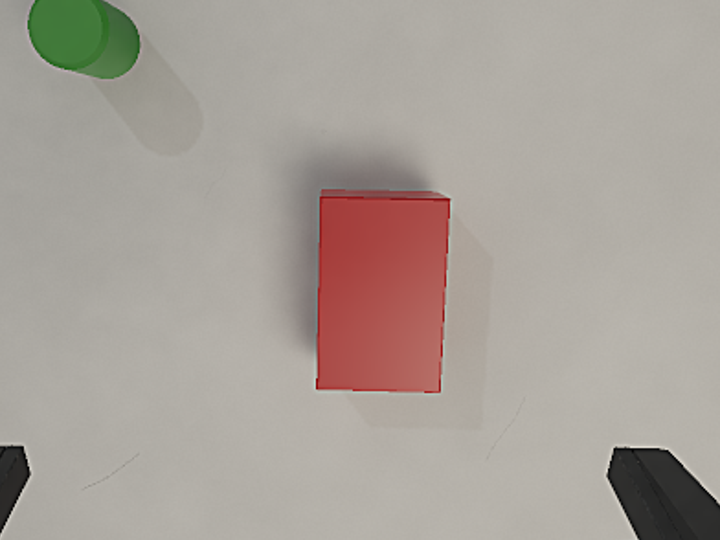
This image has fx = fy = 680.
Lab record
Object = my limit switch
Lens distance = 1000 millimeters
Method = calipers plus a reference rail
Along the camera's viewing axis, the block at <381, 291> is 198 millimeters out.
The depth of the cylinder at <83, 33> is 175 millimeters.
